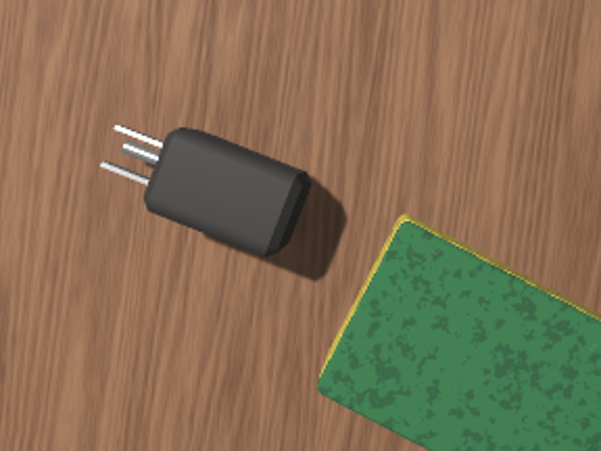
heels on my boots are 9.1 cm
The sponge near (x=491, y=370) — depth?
Its depth is about 19.8 cm.
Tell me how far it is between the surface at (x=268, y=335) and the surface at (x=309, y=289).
They're about 2.2 cm apart.
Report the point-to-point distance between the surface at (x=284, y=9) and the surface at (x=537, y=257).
Straight line: 12.4 cm.
